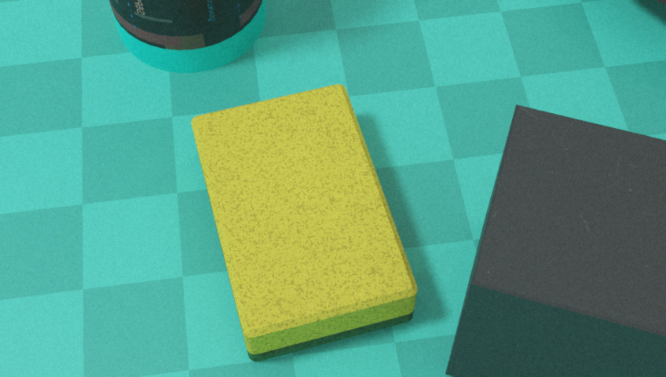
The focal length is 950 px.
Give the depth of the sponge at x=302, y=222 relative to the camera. 33.1 cm.
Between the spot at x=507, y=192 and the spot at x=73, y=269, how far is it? 16.5 cm.
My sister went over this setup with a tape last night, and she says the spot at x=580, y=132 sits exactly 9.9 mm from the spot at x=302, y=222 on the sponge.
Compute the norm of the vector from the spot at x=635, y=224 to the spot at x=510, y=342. 5.2 cm.
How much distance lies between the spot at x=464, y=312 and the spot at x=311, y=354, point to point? 7.1 cm.
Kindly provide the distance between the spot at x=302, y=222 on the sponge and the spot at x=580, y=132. I think there's been a mix-up: it looks like 9.9 cm, not 9.9 mm.
